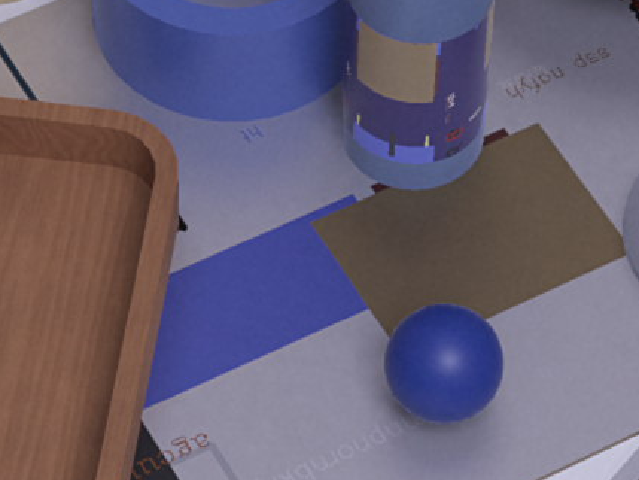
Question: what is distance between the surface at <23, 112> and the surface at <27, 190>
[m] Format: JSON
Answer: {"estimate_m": 0.03}

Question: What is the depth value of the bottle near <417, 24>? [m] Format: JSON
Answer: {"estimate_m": 1.35}

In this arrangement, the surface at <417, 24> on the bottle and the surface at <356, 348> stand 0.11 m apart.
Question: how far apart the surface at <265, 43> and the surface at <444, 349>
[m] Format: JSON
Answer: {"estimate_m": 0.13}

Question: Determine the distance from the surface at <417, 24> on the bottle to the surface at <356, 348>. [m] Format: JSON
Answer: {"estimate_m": 0.11}

